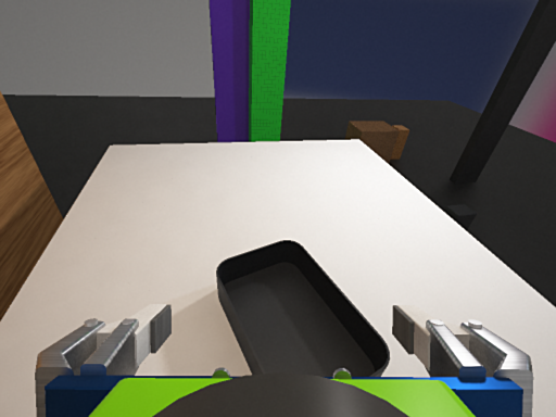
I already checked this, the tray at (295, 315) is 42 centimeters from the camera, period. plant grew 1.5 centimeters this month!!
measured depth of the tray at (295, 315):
42 centimeters
